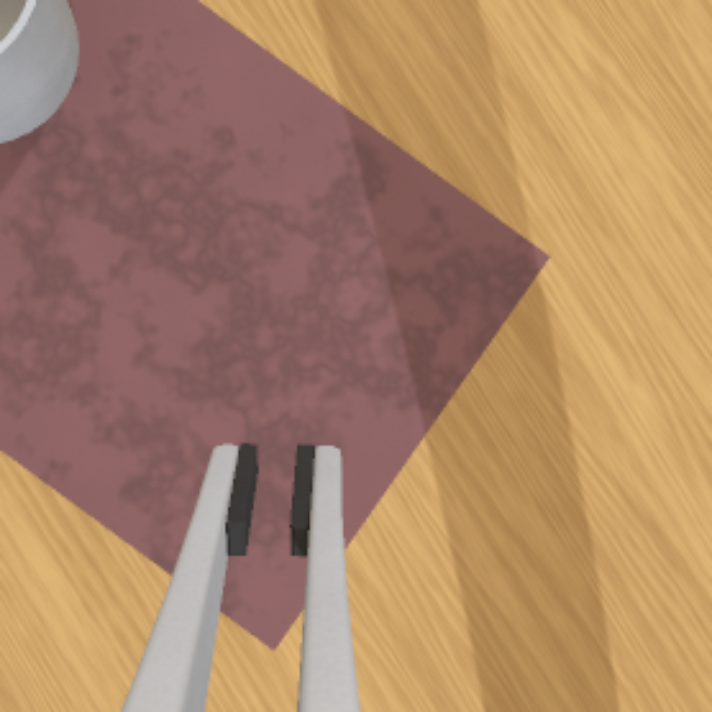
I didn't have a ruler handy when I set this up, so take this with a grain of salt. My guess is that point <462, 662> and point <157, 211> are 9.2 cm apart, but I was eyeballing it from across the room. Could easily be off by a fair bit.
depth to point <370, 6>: 52.6 cm.
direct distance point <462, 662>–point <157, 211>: 22.8 cm.
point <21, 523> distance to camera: 50.7 cm.
